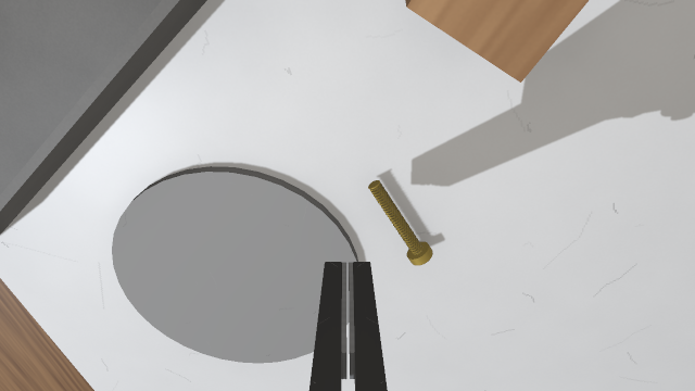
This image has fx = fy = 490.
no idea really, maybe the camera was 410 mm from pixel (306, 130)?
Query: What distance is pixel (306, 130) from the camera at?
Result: Roughly 169 mm from the viewpoint.
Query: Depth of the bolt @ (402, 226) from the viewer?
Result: The camera is 179 mm from the bolt @ (402, 226).
